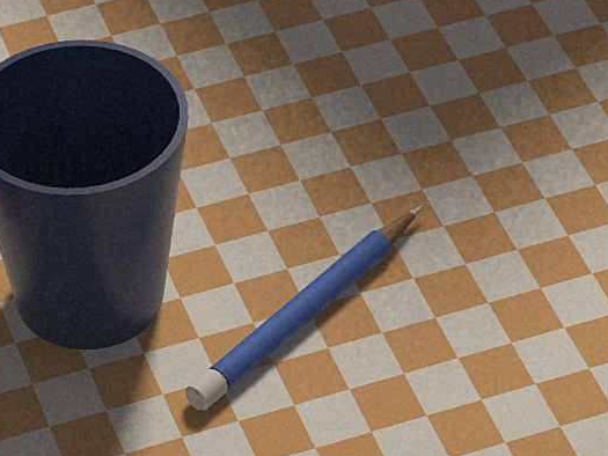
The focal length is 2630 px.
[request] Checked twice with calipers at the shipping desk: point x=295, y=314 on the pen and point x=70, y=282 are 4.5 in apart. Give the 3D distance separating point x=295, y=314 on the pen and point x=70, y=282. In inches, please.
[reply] 4.5 in
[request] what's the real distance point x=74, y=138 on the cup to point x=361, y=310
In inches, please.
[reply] ~6.4 in
